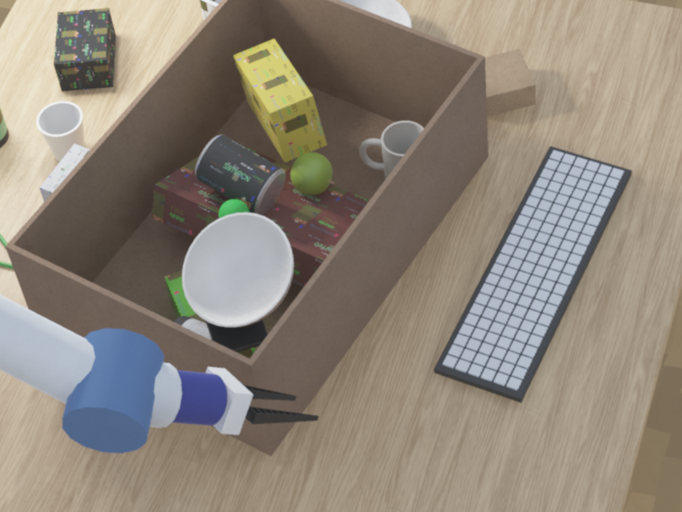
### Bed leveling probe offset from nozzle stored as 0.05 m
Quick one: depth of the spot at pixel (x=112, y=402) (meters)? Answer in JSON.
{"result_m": 2.14}

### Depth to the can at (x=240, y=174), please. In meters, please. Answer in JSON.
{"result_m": 2.61}

